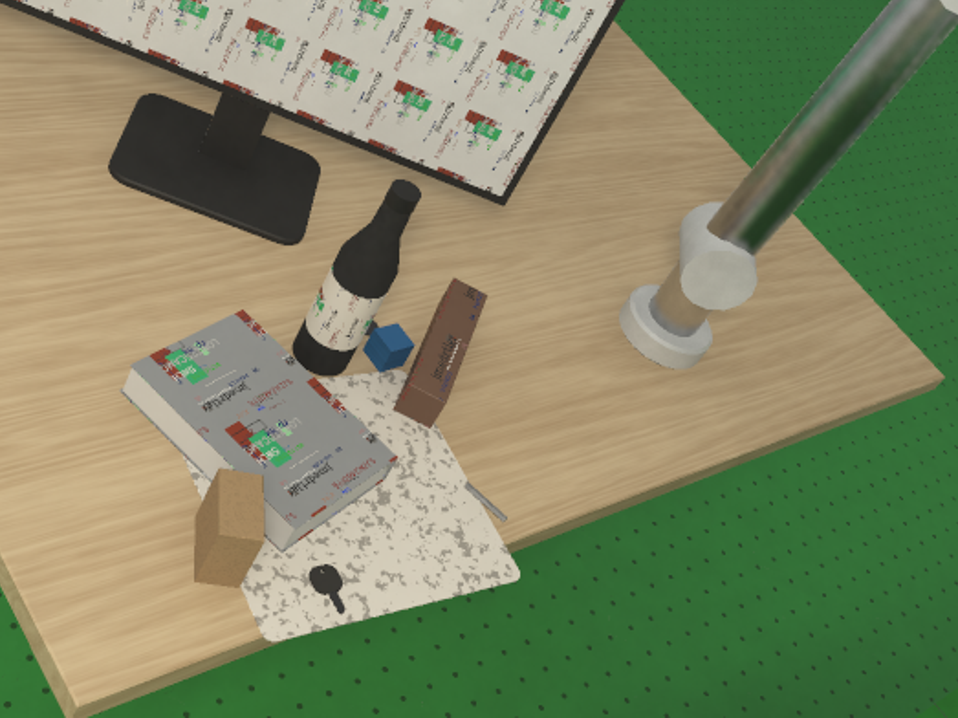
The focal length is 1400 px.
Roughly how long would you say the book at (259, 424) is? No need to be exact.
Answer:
0.22 m
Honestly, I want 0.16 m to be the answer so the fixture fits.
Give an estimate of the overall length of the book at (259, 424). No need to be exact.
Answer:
0.22 m
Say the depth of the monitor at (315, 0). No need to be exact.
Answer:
1.42 m
